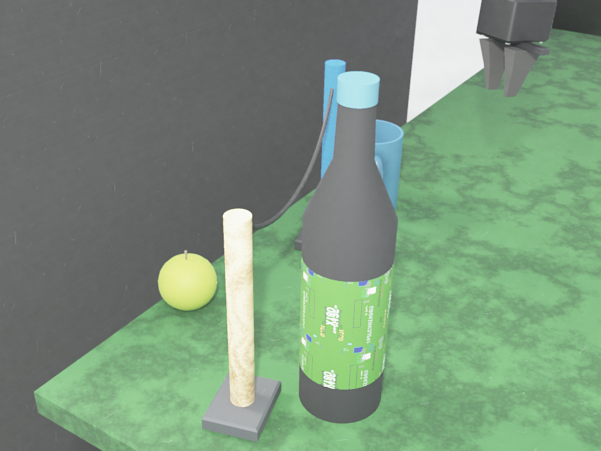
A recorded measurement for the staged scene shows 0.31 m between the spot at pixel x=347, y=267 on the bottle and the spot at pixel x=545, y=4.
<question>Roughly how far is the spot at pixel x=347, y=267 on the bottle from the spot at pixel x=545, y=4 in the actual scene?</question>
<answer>0.31 m</answer>
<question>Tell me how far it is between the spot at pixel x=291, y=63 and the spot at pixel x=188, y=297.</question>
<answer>0.86 m</answer>
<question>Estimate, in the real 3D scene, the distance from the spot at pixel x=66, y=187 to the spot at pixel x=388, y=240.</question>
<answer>0.66 m</answer>
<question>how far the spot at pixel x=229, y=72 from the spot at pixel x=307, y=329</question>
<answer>0.82 m</answer>
